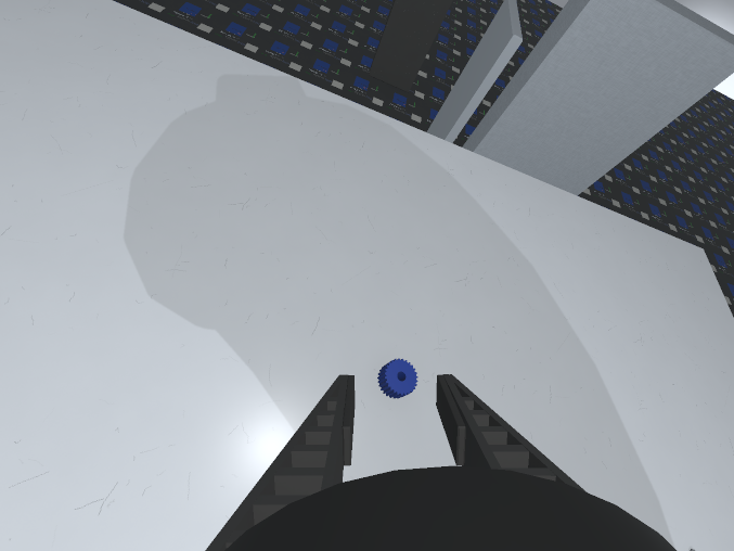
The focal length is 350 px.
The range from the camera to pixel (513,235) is 41.7 centimeters.
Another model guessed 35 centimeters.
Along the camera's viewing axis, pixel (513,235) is 41.7 centimeters out.
